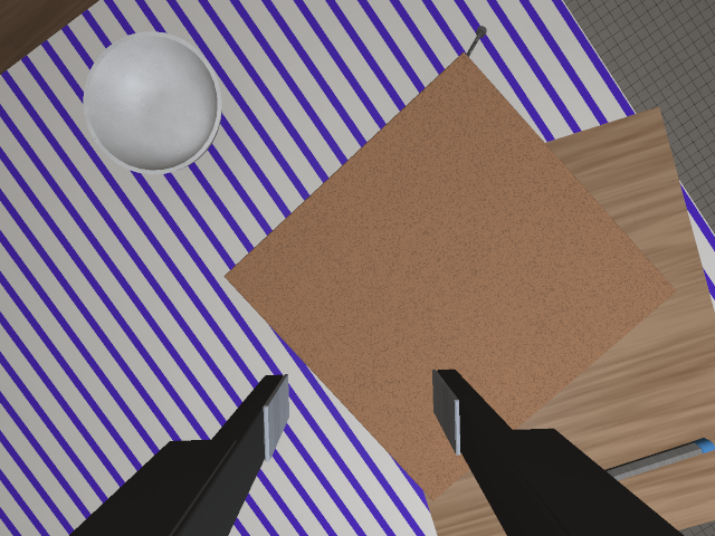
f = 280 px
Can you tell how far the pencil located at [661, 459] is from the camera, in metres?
0.213 metres
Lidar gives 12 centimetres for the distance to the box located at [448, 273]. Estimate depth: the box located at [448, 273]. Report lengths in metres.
0.12 metres
